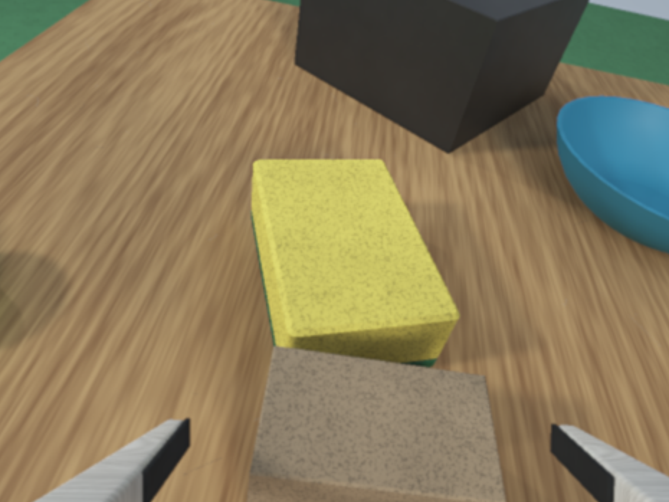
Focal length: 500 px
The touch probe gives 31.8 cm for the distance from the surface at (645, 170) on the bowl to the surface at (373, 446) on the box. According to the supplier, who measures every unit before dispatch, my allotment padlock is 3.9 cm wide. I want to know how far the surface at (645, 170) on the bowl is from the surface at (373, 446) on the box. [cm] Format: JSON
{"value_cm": 31.8}
